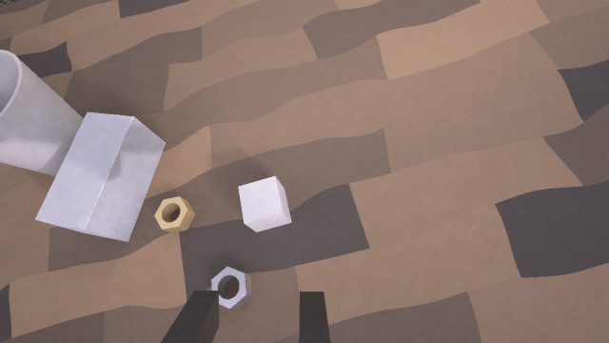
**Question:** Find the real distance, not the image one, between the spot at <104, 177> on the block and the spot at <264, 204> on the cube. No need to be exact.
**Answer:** 13 centimetres

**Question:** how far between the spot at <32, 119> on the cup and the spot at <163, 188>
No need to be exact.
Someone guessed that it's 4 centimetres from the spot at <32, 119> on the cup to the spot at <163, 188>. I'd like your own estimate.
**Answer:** 11 centimetres

